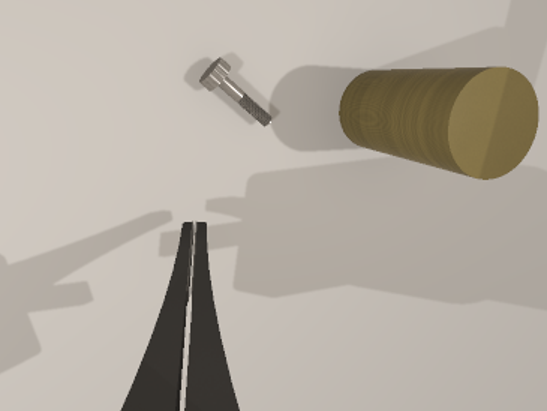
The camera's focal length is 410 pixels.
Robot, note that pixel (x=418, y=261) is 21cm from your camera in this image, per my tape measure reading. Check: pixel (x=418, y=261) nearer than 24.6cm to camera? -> Yes
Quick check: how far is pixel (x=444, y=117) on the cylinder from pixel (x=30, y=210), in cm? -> Roughly 13.6cm
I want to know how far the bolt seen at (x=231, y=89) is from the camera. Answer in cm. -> Roughly 14.2cm
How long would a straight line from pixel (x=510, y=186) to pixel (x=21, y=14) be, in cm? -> Roughly 22.5cm
